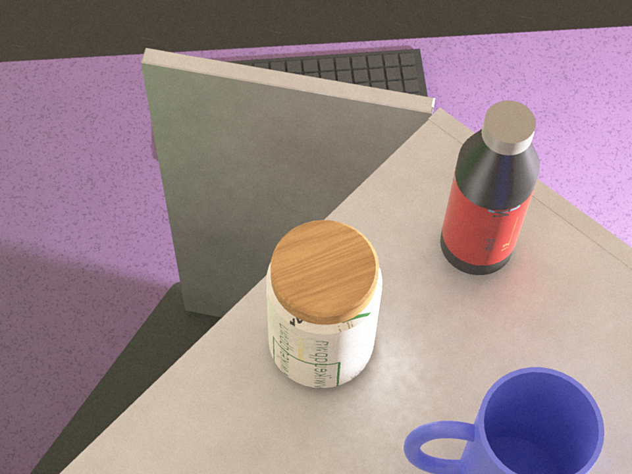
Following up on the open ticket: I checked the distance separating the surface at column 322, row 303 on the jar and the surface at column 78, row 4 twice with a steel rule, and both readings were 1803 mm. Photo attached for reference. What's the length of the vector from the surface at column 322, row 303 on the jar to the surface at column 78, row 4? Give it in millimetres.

1803

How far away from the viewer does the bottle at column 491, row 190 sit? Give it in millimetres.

751

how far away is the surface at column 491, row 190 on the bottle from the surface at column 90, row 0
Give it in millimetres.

1778

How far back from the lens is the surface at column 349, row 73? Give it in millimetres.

1442

